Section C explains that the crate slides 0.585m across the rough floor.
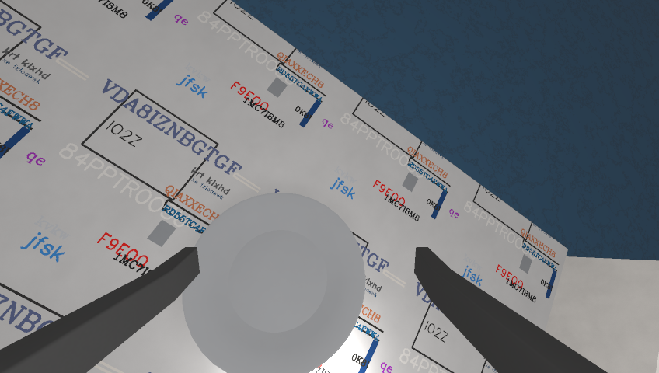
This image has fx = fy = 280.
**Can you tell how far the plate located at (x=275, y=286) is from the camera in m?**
0.368m

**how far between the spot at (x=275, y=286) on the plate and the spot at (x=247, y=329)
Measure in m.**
0.058m

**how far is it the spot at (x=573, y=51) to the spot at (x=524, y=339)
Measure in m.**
2.908m

